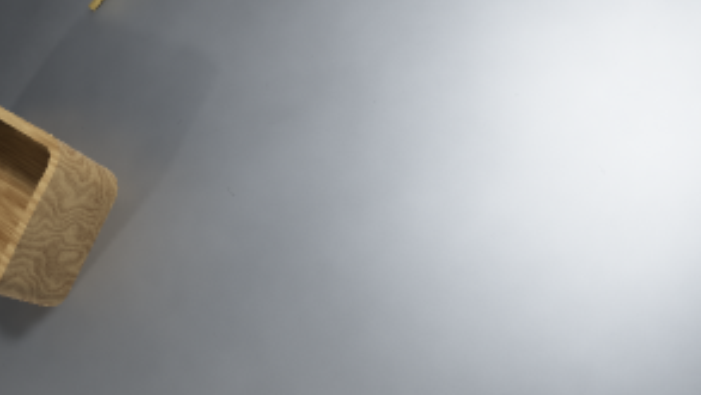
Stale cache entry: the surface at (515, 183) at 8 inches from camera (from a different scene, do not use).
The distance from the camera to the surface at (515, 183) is 9 inches.
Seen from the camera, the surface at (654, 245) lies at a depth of 8 inches.
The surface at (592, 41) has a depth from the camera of 10 inches.
